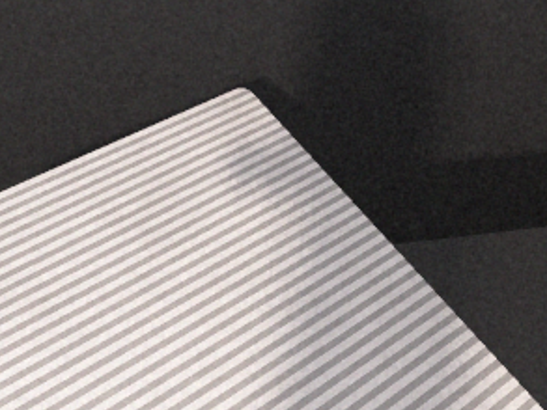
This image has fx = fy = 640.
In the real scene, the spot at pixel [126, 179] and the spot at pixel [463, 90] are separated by 42 centimeters, point to point.
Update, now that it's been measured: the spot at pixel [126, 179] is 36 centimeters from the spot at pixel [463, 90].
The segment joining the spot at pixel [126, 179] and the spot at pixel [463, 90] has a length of 36 centimeters.
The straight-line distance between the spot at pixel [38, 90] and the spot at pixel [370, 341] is 38 centimeters.
